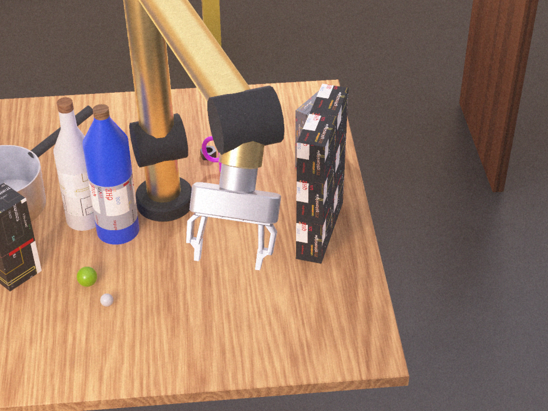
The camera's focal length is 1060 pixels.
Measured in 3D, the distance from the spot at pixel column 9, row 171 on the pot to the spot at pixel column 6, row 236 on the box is 35cm.
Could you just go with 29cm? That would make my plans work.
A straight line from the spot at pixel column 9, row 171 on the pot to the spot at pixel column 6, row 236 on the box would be 35cm long.
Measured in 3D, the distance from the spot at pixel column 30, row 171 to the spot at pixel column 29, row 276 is 29cm.
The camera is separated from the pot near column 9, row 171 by 231cm.
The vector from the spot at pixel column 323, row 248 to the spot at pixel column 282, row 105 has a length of 53cm.
